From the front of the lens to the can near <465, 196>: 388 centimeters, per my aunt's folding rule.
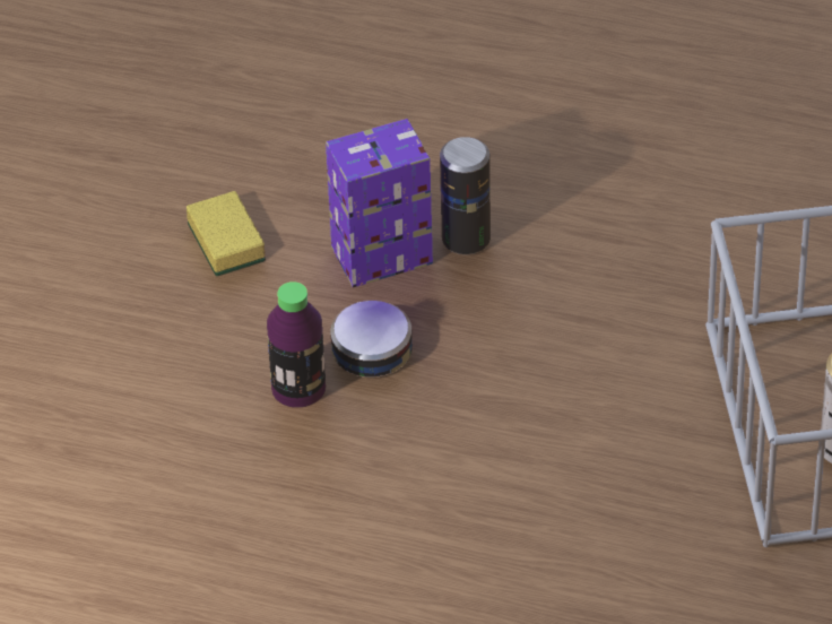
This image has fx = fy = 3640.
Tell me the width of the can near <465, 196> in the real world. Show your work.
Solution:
Depth ~ 388.0 cm (your figure)
Edges: (441, 195), (490, 195)
Apparent size = 490 - 441 = 49 px
Physical size = depth * apparent size / focal length = 388.0 * 49 / 3640 = 5.2 cm
